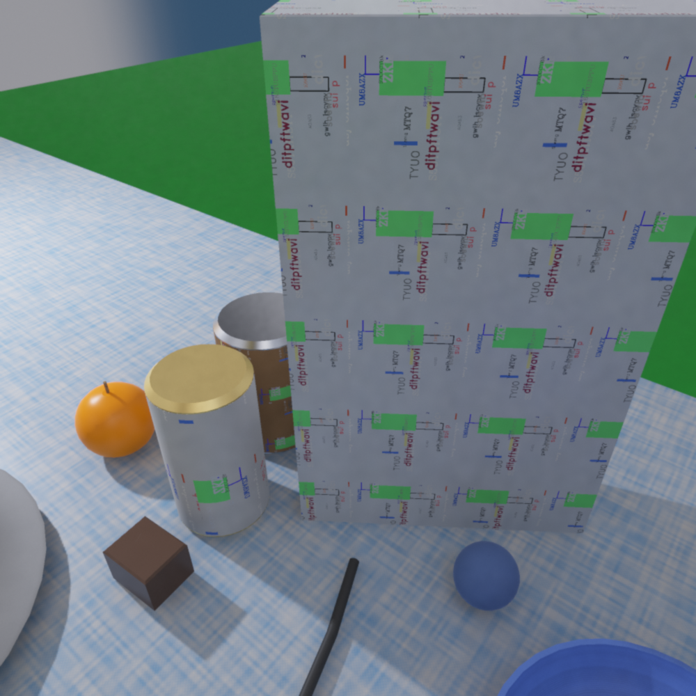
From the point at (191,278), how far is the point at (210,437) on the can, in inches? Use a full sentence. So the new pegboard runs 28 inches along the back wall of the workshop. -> Measured in 3D, the distance from the point at (210,437) on the can to the point at (191,278) is 15.4 inches.
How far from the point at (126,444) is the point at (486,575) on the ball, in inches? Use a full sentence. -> A string stretched from the point at (486,575) on the ball to the point at (126,444) would measure 10.8 inches.
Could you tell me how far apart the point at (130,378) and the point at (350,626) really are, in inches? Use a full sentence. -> The vector from the point at (130,378) to the point at (350,626) has a length of 12.3 inches.
